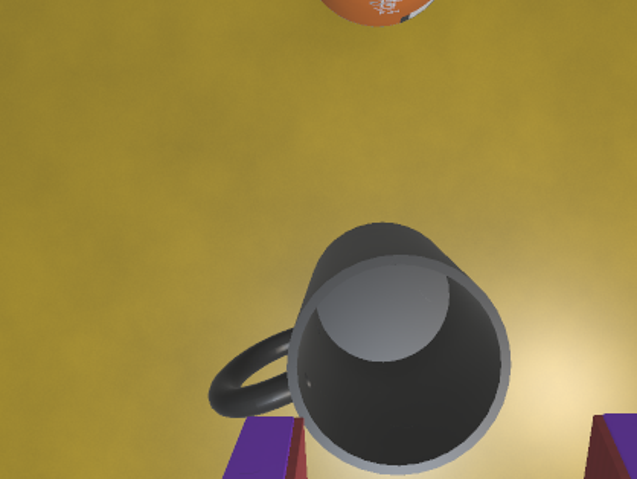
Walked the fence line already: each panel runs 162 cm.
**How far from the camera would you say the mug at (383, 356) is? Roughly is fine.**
32 cm.

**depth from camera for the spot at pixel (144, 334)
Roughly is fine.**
The camera is 33 cm from the spot at pixel (144, 334).

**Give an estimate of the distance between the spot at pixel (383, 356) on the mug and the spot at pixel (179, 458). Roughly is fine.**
I get 11 cm.

